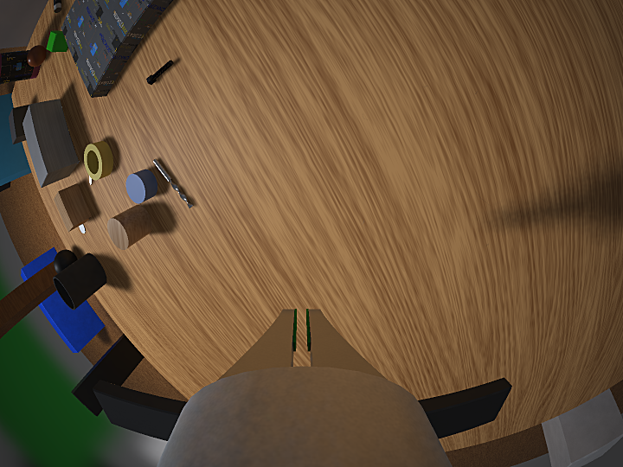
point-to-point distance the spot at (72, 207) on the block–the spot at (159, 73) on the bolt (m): 0.262
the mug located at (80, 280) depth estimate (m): 0.319
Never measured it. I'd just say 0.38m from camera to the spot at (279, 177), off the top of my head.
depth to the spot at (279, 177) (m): 0.227
